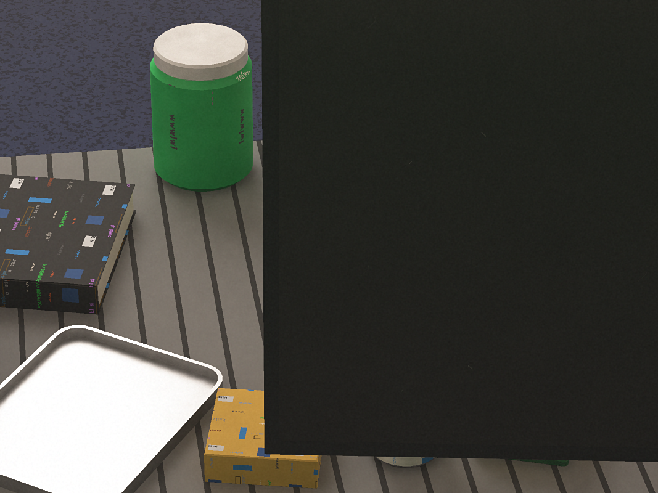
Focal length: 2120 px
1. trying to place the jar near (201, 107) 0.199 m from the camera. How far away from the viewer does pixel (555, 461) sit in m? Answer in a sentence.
Relative to the camera, pixel (555, 461) sits at a depth of 1.488 m.
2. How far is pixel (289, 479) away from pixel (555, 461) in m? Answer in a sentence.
Measured point to point, pixel (289, 479) and pixel (555, 461) are 0.189 m apart.
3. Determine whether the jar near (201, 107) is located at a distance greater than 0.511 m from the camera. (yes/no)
yes
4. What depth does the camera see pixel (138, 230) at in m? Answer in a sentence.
Measured from the camera, pixel (138, 230) is 1.738 m away.
